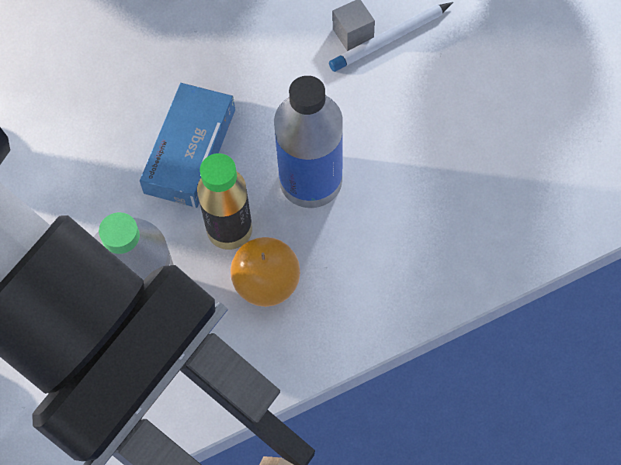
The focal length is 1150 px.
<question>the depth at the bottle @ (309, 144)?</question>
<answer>Depth: 96.5 cm.</answer>
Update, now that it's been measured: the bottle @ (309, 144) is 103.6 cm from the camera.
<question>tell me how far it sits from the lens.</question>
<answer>It's 103.6 cm away.</answer>
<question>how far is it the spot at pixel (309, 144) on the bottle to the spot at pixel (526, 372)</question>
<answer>I get 85.4 cm.</answer>
